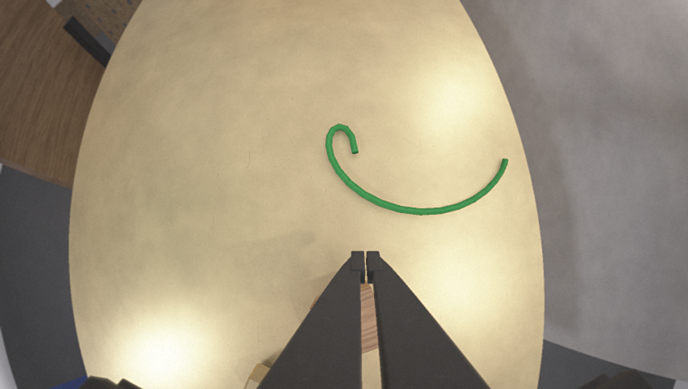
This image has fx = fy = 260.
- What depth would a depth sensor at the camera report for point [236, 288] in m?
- approx. 0.195 metres
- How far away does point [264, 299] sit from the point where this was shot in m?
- approx. 0.194 metres
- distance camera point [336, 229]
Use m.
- approx. 0.207 metres
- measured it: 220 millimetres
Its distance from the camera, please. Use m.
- 0.22 metres
